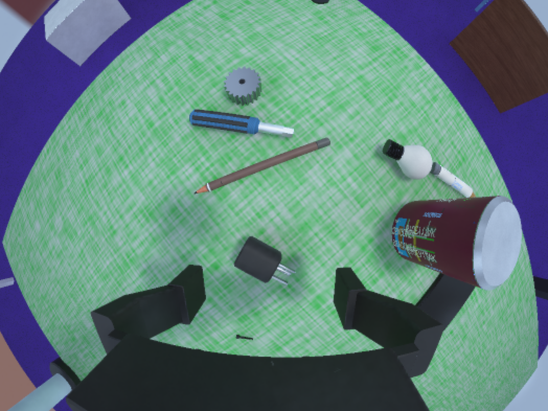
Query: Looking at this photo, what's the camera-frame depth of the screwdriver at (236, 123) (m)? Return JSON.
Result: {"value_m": 0.2}
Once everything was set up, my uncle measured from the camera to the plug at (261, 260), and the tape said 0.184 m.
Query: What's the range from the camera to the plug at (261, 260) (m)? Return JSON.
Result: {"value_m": 0.184}
